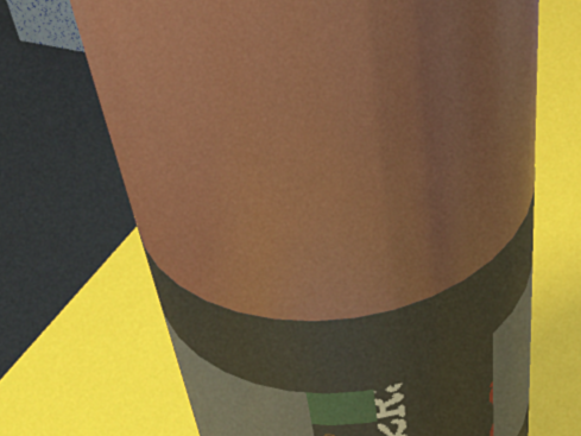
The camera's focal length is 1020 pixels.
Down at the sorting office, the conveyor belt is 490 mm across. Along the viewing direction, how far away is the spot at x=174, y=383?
393 mm
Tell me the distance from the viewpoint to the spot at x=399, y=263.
186 mm
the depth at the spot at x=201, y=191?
180 mm
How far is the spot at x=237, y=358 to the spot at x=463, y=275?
49 mm
